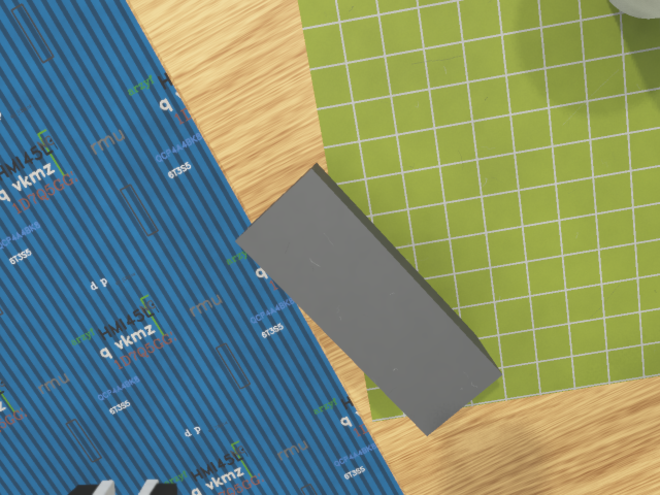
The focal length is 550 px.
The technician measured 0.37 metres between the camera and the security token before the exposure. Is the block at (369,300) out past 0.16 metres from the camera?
yes
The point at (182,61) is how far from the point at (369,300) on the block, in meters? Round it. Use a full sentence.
A straight line from the point at (369,300) on the block to the point at (182,61) would be 0.15 metres long.
